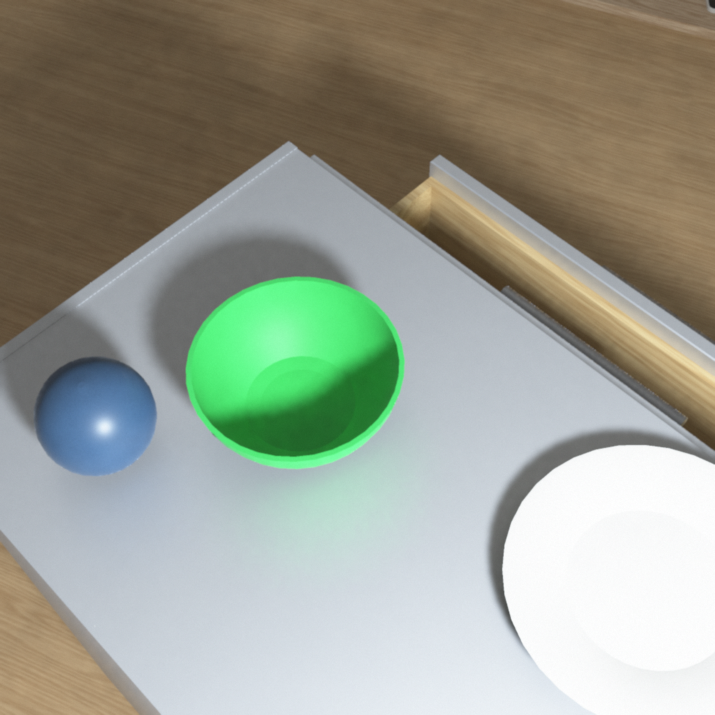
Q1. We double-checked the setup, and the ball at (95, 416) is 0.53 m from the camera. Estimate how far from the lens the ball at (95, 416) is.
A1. 0.53 m.

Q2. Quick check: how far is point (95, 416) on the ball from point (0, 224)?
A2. Approximately 0.906 m.

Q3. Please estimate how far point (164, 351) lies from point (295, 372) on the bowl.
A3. Approximately 0.081 m.

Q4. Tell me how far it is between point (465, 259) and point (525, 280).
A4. Approximately 0.069 m.

